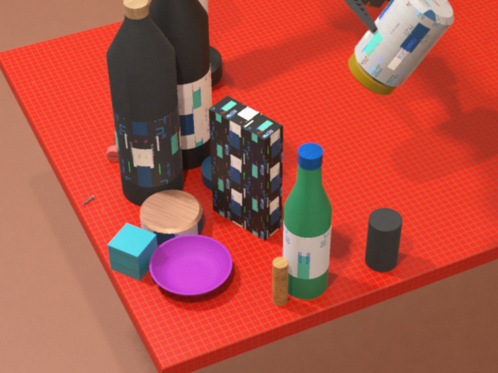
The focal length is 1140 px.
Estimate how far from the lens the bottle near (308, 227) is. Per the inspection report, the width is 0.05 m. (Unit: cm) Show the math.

Physical span = 5.0 cm (from the question)
Edges: (284, 220), (331, 222)
Apparent span = √((331 − 284)² + (222 − 220)²) = 47 px
Depth = focal length × physical span / apparent span = 1140 × 5.0 / 47 = 121.3 cm
